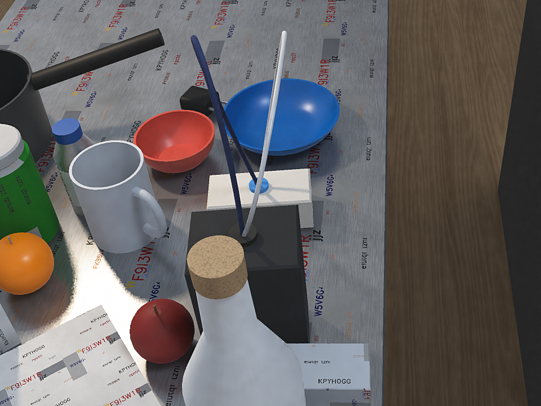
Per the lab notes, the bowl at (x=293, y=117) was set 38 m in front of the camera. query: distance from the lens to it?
That 38 m doesn't fit this picture. I'd estimate 37.8 in.

